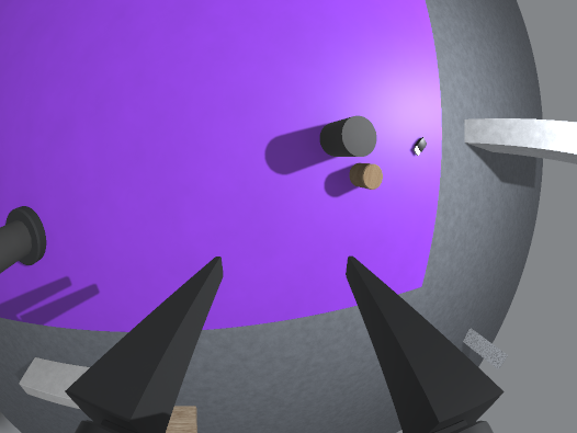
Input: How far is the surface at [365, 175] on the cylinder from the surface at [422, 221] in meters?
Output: 0.19 m
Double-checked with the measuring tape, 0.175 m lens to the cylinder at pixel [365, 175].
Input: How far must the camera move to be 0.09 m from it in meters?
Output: 0.085 m
